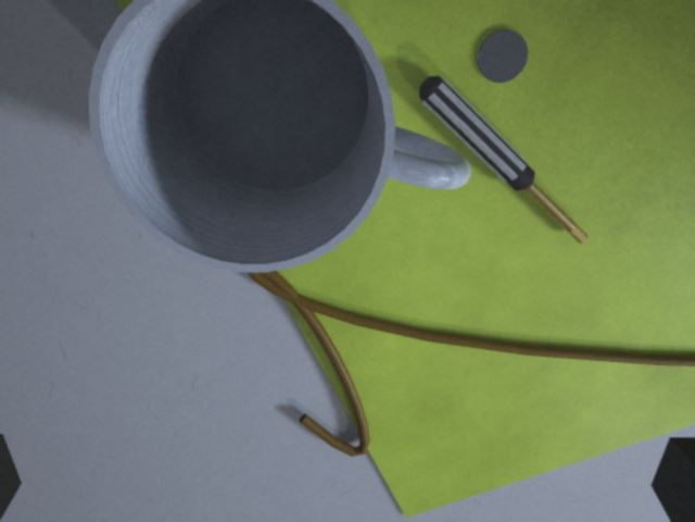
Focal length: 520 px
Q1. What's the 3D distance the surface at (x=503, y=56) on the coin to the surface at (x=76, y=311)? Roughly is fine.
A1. 10 inches.

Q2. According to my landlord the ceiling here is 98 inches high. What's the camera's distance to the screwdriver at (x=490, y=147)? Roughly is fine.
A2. 9 inches.

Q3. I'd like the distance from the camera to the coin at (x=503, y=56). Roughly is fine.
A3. 9 inches.

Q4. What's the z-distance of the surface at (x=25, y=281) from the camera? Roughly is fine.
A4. 11 inches.

